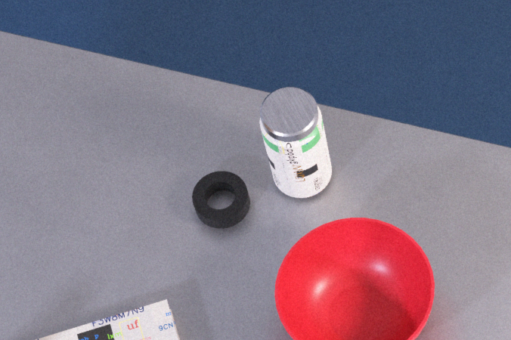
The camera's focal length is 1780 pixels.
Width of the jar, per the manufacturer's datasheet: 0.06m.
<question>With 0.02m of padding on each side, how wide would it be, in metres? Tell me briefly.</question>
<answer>Going by the figure you gave, it's 0.1m.</answer>
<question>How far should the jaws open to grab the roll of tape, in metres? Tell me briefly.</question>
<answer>In reality, the roll of tape is 0.06m wide.</answer>
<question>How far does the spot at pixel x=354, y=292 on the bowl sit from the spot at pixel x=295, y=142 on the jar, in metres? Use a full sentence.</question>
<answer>From the spot at pixel x=295, y=142 on the jar to the spot at pixel x=354, y=292 on the bowl it is 0.17m.</answer>
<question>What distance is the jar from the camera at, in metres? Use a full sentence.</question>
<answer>Seen from the camera, the jar lies at a depth of 1.78m.</answer>
